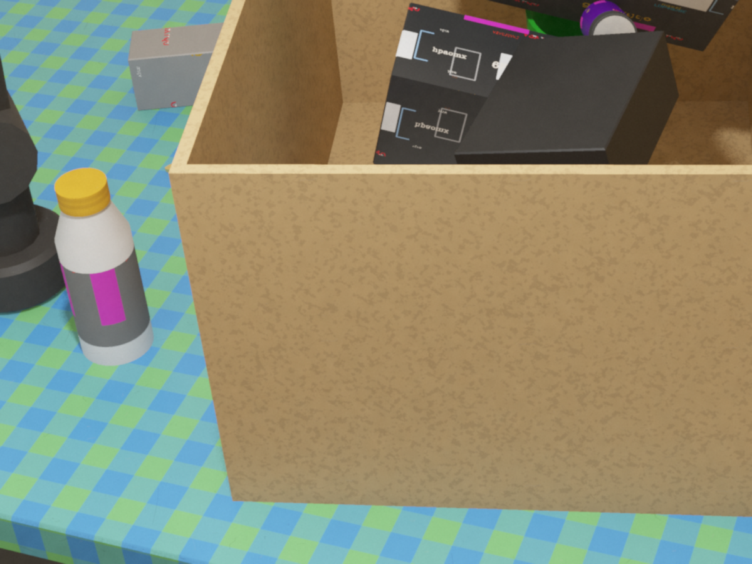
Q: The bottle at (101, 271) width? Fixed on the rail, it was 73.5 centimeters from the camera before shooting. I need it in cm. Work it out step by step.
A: Distance = 73.5 cm (as stated)
Edge pixels: (63, 275), (136, 257)
Span in the image = √((136 − 63)² + (275 − 257)²) = 75 px
Focal length ≈ 1730 px
True span = distance × span in the image ÷ focal length = 73.5 × 75 ÷ 1730 = 3.2 cm
